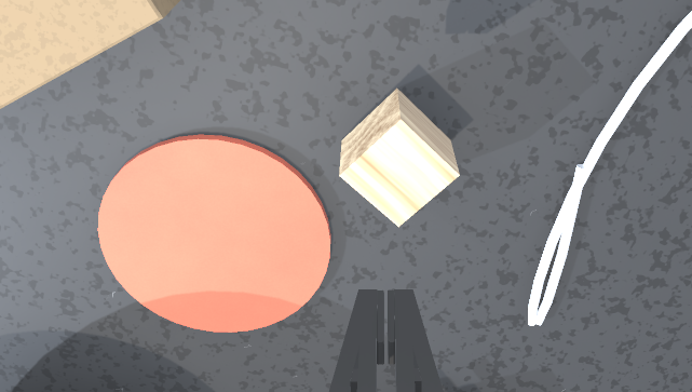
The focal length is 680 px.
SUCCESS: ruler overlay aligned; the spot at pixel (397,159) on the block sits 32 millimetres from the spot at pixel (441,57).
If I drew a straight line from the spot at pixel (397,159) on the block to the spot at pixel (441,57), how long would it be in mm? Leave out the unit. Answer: 32
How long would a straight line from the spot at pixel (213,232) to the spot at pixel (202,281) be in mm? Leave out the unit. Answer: 19
